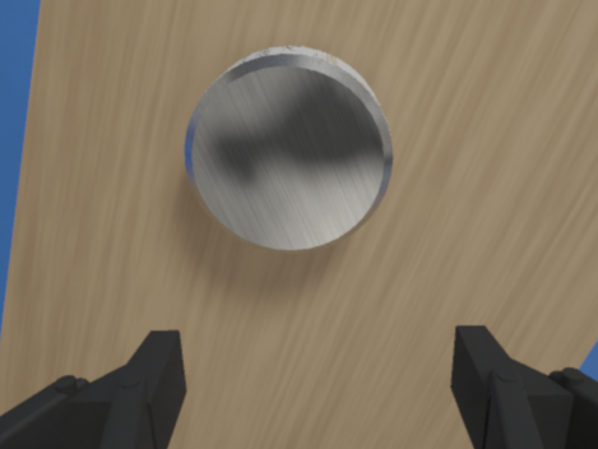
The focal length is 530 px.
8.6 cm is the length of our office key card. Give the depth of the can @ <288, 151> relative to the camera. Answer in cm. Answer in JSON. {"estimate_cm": 20.8}
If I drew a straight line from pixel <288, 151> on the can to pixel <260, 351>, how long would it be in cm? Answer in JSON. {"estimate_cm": 13.1}
